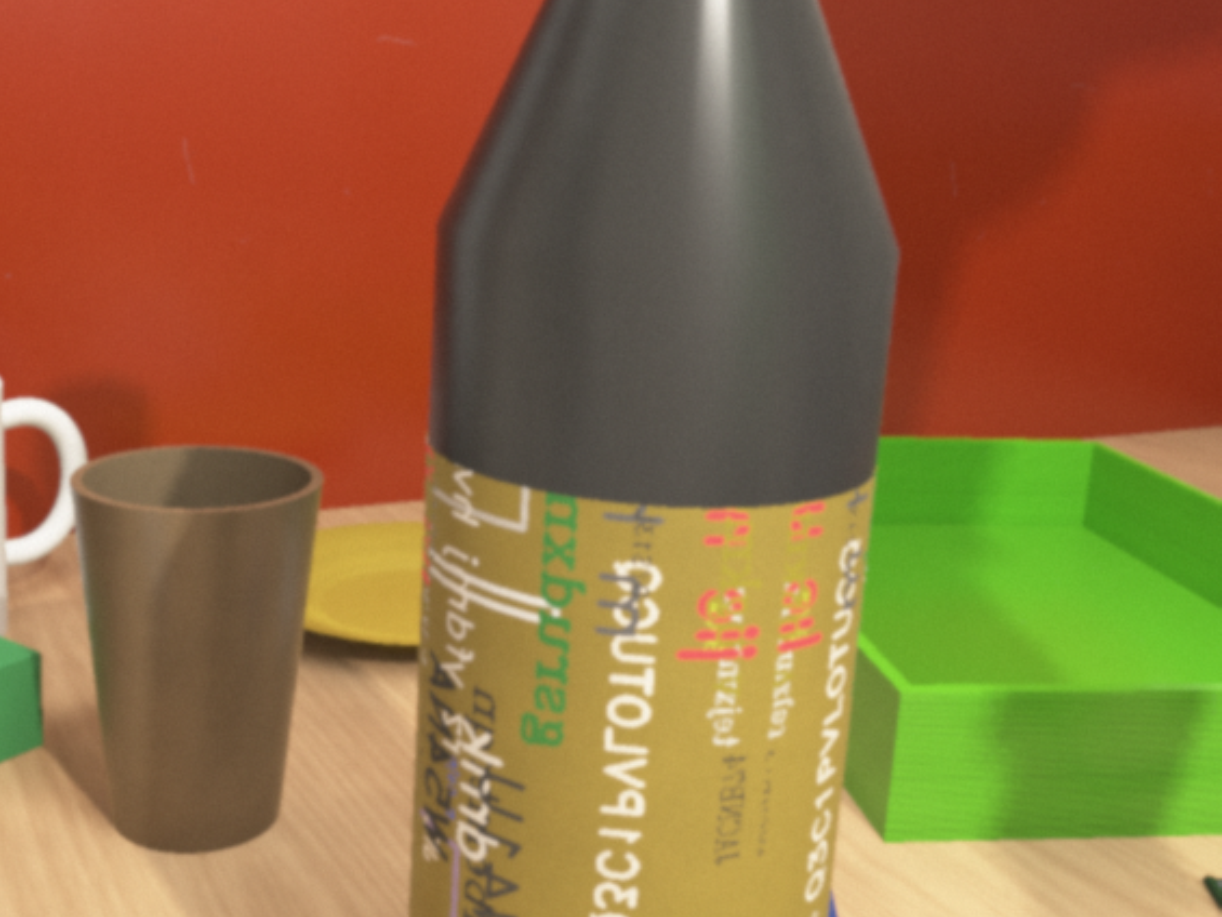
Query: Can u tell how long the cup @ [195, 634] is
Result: ~11.4 centimeters
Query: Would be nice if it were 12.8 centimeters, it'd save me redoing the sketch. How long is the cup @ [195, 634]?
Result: ~11.4 centimeters
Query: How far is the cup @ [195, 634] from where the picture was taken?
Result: ~37.3 centimeters
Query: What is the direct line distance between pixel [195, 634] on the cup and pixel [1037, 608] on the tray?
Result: ~38.8 centimeters
